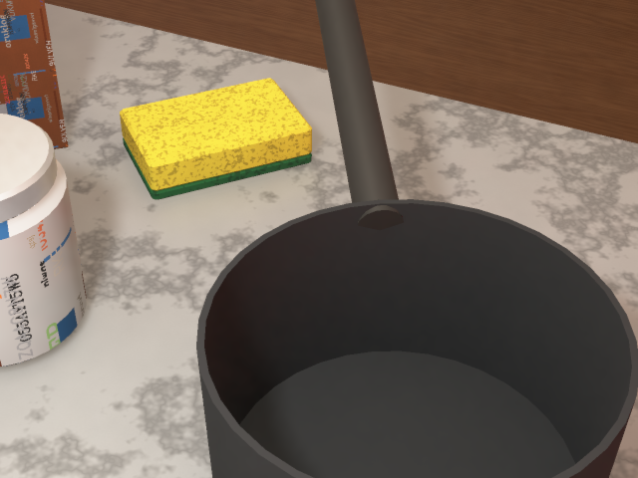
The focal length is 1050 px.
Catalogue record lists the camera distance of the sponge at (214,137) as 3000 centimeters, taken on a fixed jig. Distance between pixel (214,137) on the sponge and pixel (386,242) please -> 18.7 centimeters.
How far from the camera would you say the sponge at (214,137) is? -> Roughly 63.5 centimeters. The 3000 centimeters figure must have the wrong number or unit.
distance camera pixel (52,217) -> 48.8 centimeters.
